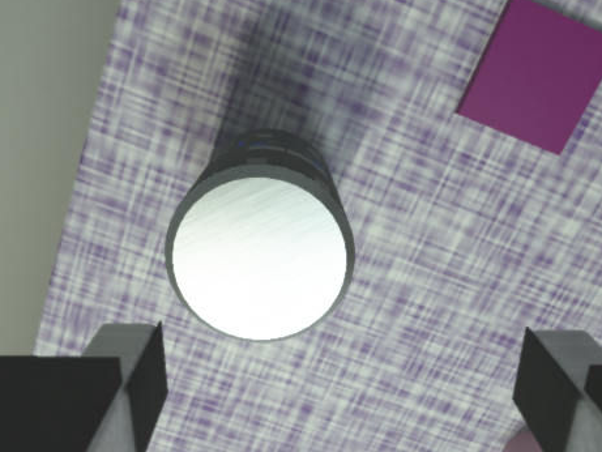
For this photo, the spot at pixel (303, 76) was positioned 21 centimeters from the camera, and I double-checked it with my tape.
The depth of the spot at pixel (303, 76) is 21 centimeters.
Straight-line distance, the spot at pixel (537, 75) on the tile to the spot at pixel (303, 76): 9 centimeters.
